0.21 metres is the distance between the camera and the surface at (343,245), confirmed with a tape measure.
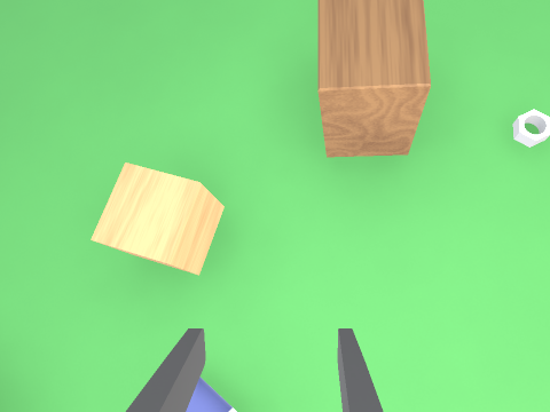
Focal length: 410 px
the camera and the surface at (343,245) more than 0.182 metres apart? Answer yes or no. yes
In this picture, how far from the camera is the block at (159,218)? 0.189 metres
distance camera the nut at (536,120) 0.207 metres
